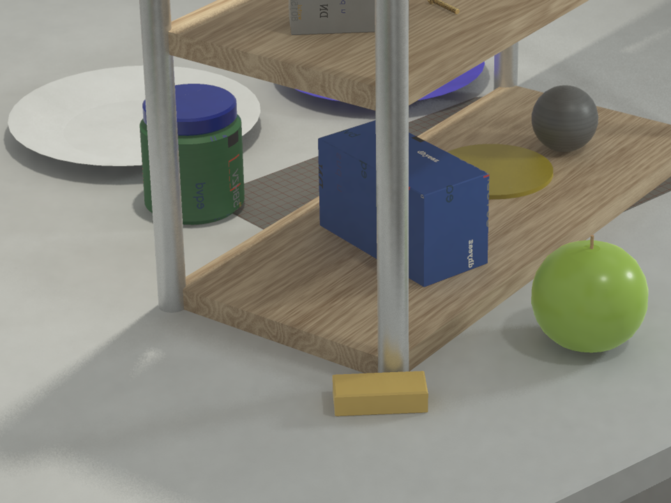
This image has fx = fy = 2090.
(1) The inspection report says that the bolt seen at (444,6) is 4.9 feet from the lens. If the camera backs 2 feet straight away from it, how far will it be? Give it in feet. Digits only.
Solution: 6.9
